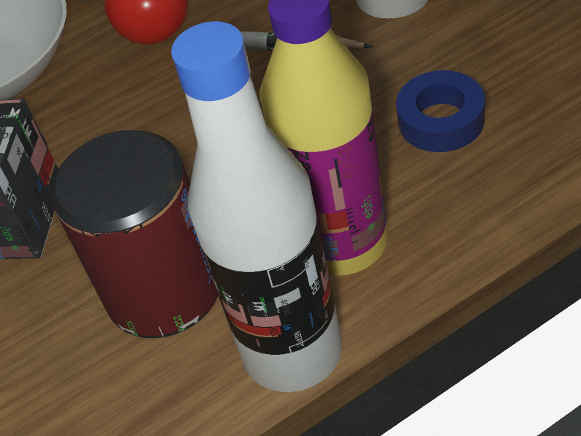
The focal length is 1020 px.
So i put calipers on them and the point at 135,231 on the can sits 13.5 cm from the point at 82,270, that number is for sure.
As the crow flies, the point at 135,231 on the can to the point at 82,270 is 13.5 cm.
